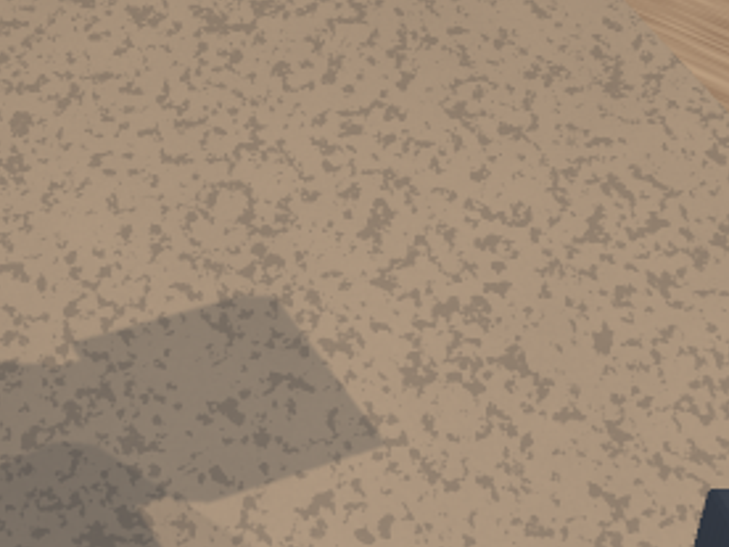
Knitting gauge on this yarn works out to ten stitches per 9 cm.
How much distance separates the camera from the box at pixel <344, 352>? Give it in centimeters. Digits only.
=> 14.8
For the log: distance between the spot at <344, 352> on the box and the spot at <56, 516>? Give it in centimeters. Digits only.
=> 4.2
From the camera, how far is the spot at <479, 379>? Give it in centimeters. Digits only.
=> 14.8
